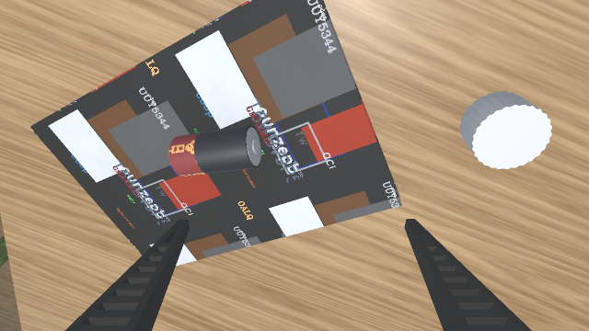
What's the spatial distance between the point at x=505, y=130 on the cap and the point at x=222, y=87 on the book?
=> Approximately 157 millimeters
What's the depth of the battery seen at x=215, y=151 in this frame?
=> Approximately 184 millimeters
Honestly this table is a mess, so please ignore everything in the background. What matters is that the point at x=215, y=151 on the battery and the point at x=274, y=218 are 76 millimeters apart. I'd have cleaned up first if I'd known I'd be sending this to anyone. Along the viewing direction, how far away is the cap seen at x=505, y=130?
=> Approximately 166 millimeters
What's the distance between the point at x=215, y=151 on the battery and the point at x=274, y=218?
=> 76 millimeters
